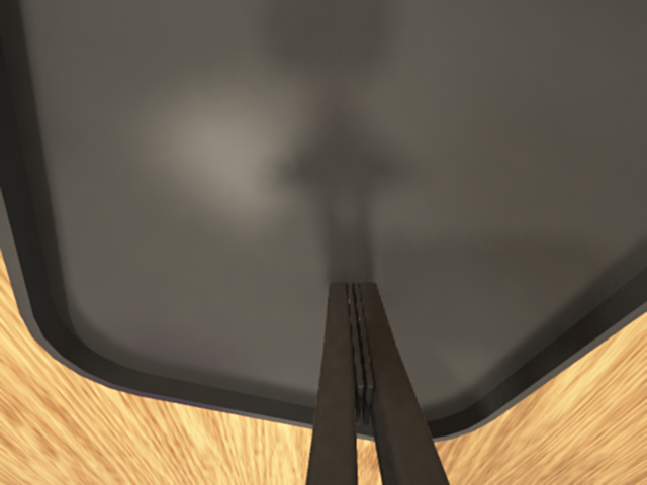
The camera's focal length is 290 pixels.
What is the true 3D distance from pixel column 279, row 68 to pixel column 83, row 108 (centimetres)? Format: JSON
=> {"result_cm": 5.6}
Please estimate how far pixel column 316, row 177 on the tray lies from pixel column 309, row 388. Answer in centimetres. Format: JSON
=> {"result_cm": 11.7}
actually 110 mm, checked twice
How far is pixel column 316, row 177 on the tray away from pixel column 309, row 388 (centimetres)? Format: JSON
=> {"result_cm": 11}
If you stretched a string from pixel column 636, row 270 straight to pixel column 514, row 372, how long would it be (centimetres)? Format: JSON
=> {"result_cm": 6.4}
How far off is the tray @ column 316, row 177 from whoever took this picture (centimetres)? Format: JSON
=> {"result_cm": 8.5}
